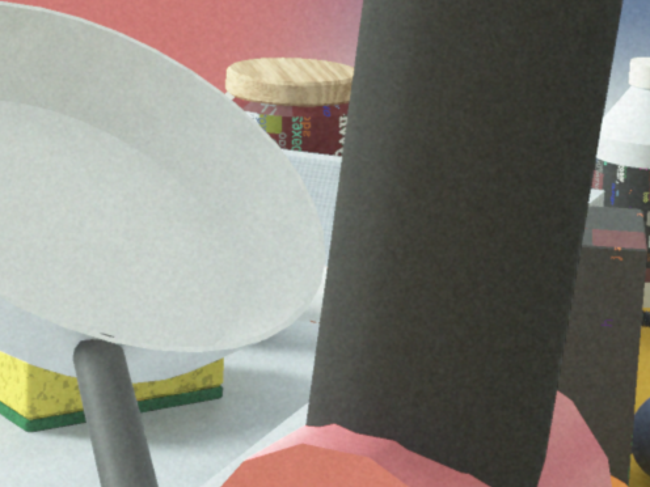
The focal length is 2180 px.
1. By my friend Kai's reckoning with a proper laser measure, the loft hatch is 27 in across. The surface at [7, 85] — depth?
~43.1 in
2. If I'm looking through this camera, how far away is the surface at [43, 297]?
~39.2 in
